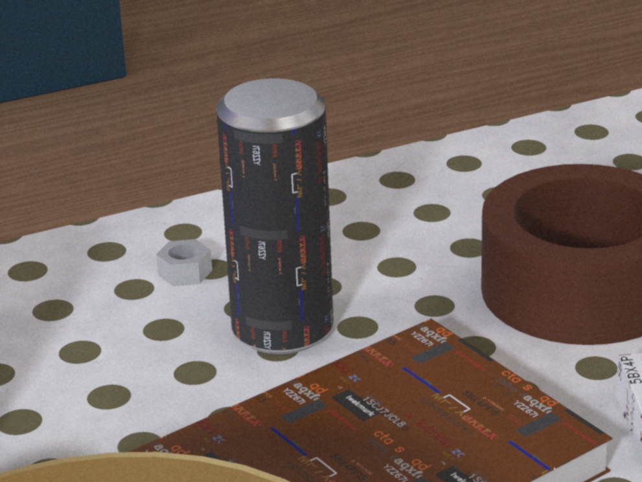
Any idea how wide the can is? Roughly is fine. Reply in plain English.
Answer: roughly 2 inches
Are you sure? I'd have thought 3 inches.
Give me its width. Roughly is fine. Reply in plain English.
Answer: Maybe 2 inches.
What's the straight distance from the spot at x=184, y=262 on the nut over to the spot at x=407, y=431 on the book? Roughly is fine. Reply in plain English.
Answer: roughly 8 inches
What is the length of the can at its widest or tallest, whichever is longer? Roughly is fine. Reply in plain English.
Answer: It's about 6 inches long.
